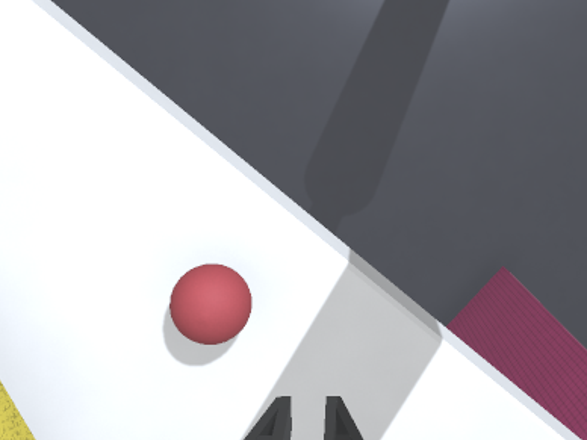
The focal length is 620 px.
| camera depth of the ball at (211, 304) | 222mm. |
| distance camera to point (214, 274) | 228mm. |
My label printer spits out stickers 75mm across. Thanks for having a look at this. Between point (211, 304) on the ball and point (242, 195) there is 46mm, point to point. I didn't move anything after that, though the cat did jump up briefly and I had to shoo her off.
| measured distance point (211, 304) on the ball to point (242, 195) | 46mm. |
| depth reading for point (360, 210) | 1217mm. |
